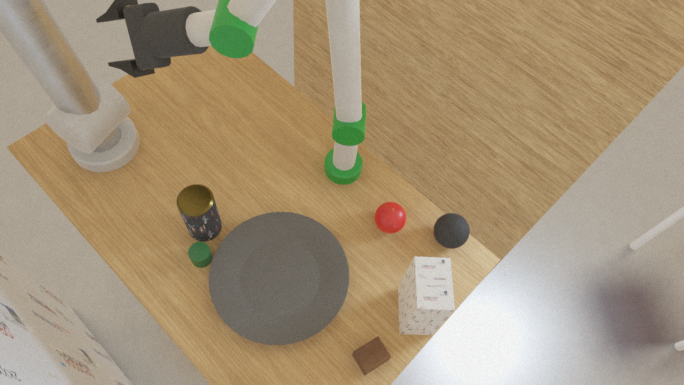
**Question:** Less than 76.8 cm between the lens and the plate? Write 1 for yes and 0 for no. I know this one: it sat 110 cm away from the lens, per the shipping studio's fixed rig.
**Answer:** 0

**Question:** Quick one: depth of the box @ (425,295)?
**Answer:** That's 91.8 cm.

